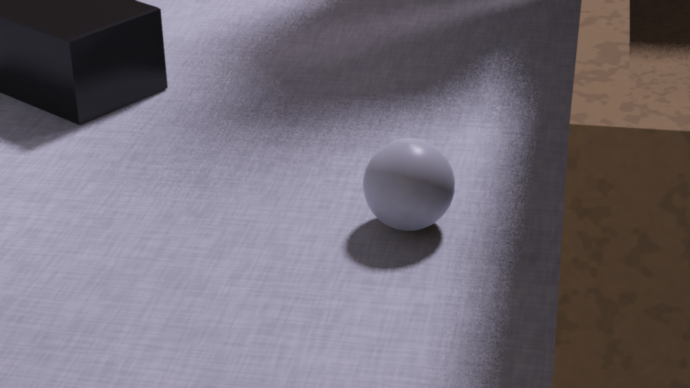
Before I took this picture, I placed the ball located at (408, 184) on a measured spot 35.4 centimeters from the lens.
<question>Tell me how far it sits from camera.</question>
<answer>35.4 centimeters</answer>
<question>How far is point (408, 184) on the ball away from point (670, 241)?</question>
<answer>Around 20.6 centimeters</answer>
